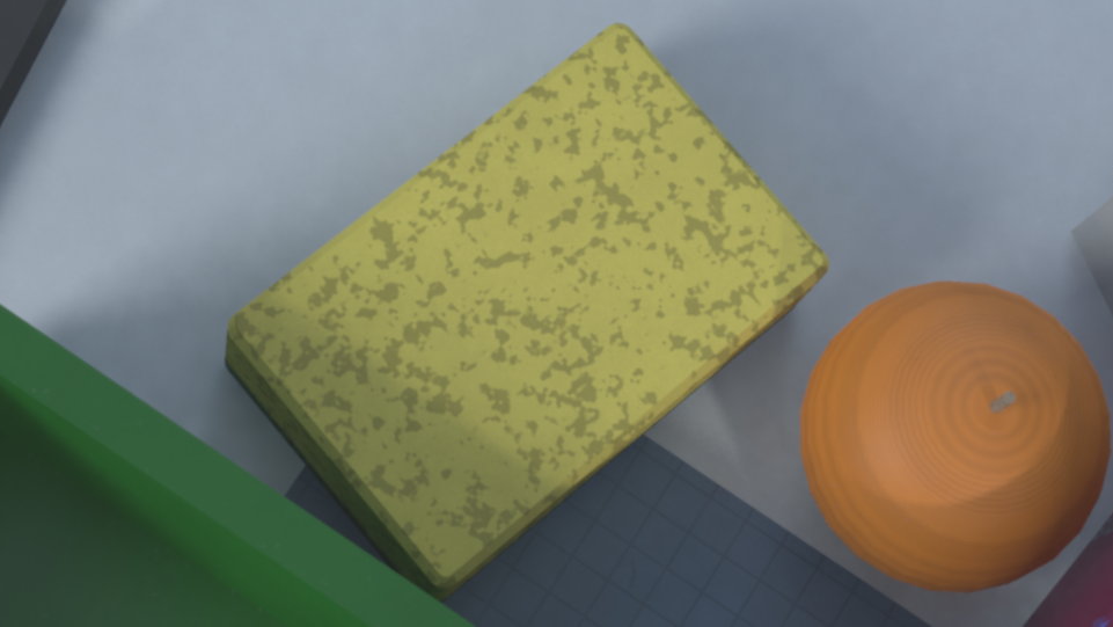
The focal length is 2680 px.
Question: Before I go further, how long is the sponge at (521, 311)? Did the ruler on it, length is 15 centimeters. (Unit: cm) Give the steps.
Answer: True size ≈ 15.0 cm (your figure)
Answer: 15.0 cm
